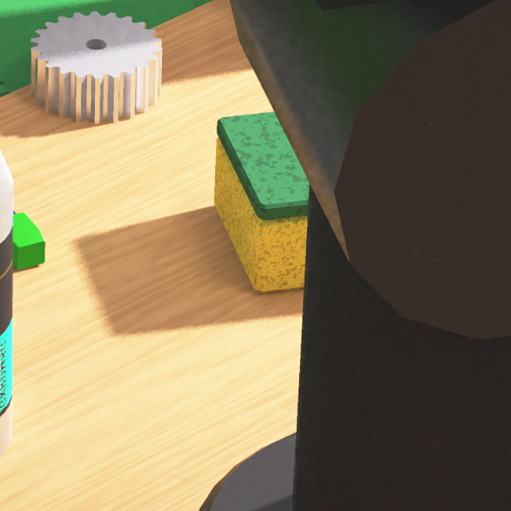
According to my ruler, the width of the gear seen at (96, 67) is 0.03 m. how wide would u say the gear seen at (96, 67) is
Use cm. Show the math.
Real span = 3.0 cm (given)
No estimate is needed, so the answer is 3.0 cm.
